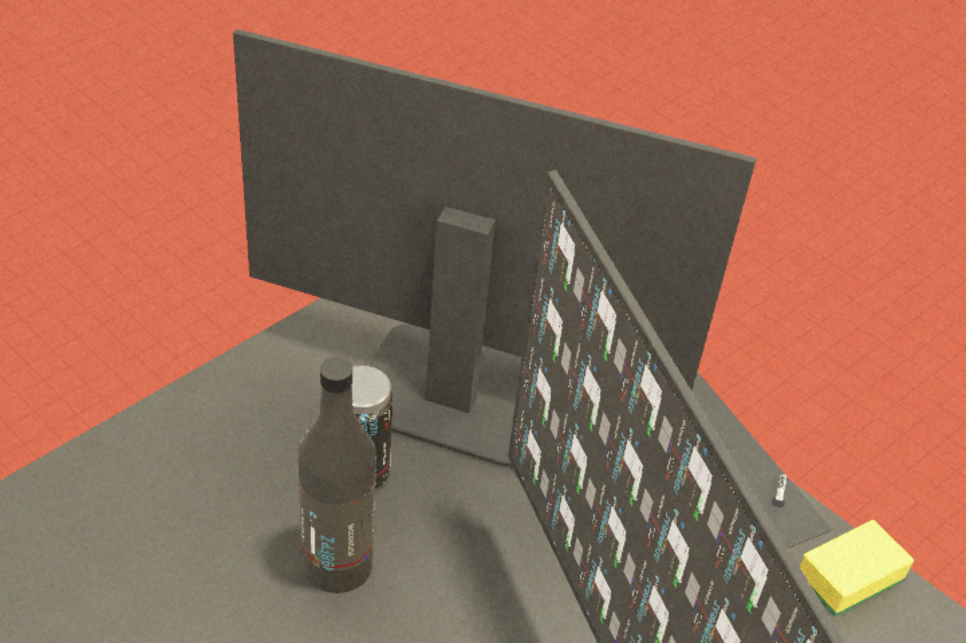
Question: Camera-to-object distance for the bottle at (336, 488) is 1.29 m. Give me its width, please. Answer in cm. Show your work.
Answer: Depth = 129.0 cm (from the question)
Endpoints: (299, 474), (374, 474)
Apparent size = 374 - 299 = 75 px
Focal length ≈ 1410 px
Actual size = depth * apparent size / focal length = 129.0 * 75 / 1410 = 6.9 cm
